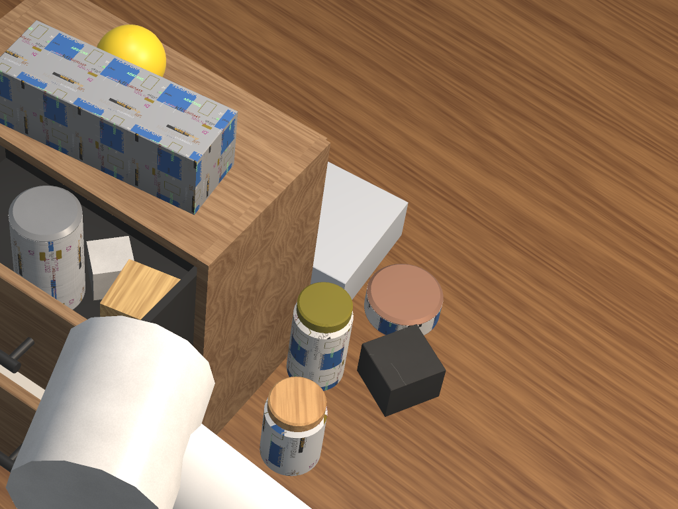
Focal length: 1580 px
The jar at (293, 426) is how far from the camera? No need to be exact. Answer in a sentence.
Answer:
I'd say 154 cm.
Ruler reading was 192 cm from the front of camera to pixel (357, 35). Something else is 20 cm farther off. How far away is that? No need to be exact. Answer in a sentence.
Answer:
Going by the figure you gave, it's 212 cm.
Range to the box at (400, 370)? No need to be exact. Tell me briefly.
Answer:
Depth: 156 cm.
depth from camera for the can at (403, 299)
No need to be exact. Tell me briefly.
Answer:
Depth: 163 cm.
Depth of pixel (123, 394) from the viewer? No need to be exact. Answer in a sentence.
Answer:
That's 83 cm.
